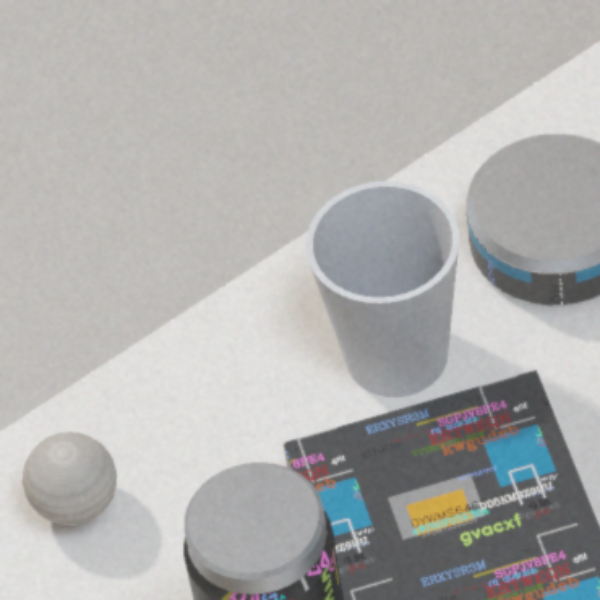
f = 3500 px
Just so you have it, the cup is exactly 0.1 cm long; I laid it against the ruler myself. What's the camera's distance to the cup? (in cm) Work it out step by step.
0.1 cm can't be right, so I'll go by the picture.
Real size ~ 10.4 cm
Edge pixels: (382, 182), (382, 396)
Size in pixels = 396 - 182 = 214 px
Distance = focal length * real size / size in pixels = 3500 * 10.4 / 214 = 170.1 cm
